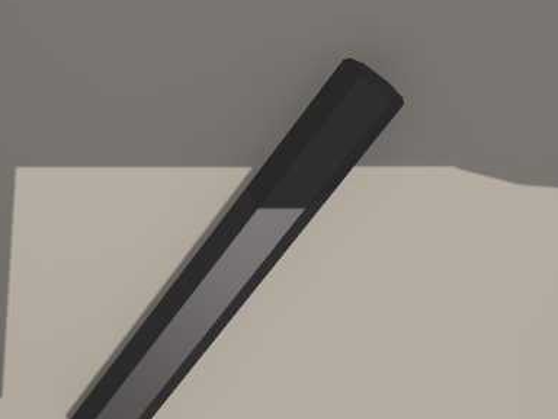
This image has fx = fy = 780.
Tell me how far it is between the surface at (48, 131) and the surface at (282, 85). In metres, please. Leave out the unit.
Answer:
0.033
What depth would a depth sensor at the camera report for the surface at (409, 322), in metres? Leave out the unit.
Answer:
0.114
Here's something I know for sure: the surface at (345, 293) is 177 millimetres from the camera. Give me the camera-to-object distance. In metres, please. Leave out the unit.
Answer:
0.177
